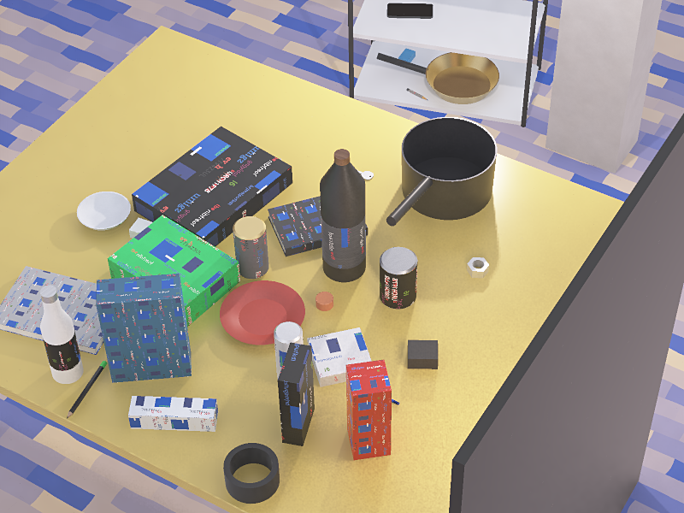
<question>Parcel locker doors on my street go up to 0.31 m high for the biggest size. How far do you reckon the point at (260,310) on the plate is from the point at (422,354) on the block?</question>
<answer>0.35 m</answer>
